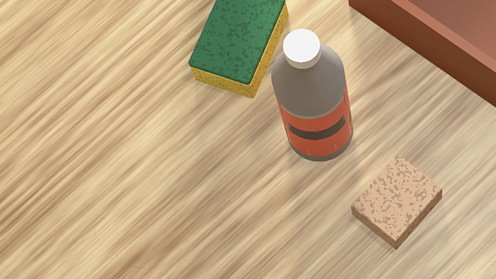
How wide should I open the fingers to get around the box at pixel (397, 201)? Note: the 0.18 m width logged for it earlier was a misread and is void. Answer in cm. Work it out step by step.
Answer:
Distance from the camera ≈ 119.7 cm
Edge pixels: (371, 229), (421, 173)
Apparent size = √((421 − 371)² + (229 − 173)²) = 75 px
Focal length ≈ 1310 px
Actual size = distance from the camera × apparent size / focal length = 119.7 × 75 / 1310 = 6.9 cm
